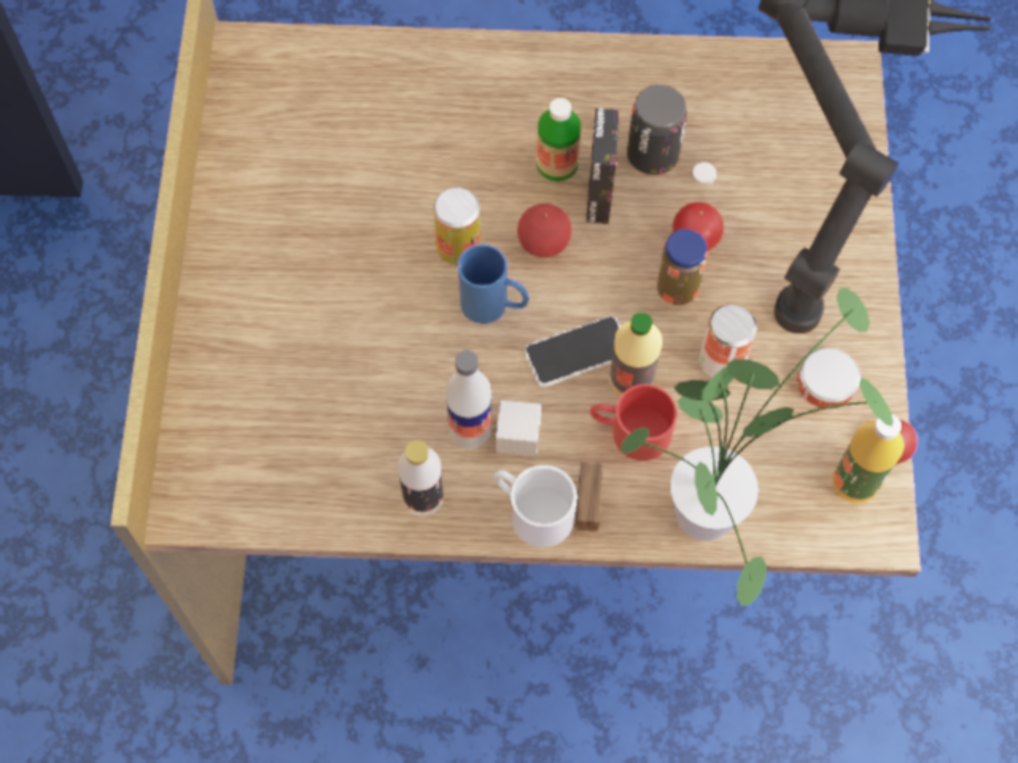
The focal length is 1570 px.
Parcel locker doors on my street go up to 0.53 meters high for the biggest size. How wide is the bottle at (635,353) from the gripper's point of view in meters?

0.06 meters.

